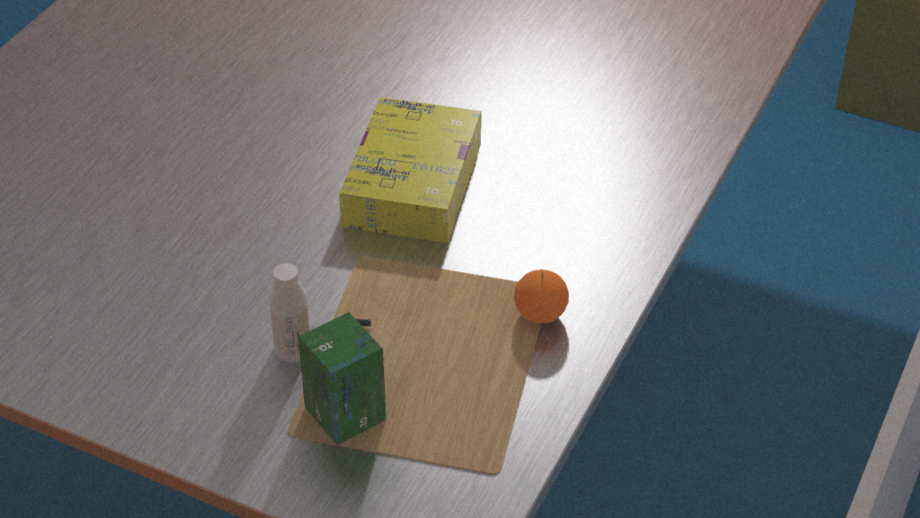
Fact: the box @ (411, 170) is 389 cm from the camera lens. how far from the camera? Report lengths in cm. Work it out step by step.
Depth: about 389.0 cm (as stated)
So the depth is 389.0 cm.
